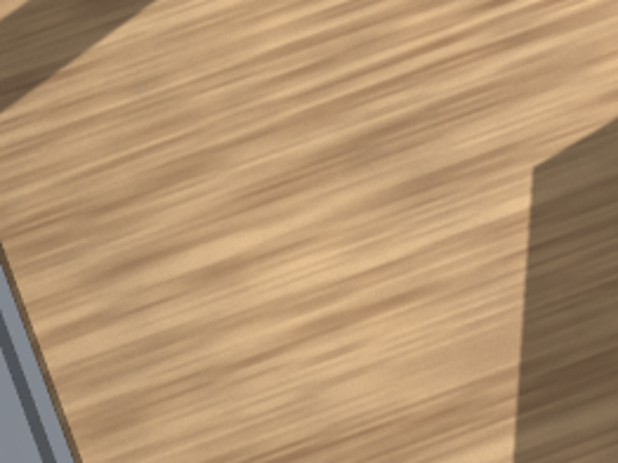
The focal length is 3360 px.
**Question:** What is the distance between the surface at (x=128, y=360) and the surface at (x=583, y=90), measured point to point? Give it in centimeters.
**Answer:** 17.2 cm

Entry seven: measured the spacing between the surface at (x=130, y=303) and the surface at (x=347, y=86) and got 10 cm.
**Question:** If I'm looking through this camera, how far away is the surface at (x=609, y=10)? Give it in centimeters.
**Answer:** 107.9 cm

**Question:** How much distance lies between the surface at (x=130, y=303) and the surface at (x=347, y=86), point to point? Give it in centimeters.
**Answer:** 10 cm

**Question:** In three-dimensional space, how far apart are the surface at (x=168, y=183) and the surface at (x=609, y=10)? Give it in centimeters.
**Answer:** 15.2 cm

